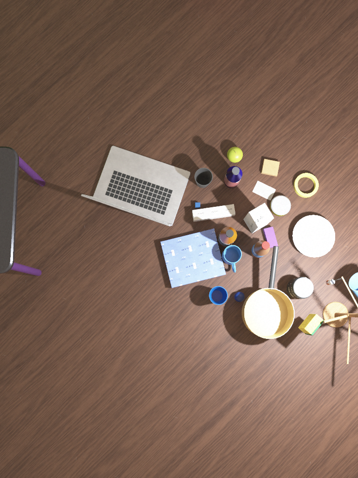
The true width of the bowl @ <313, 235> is 0.17 m.
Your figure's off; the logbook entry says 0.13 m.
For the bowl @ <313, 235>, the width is 0.13 m.
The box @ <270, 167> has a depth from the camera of 1.84 m.
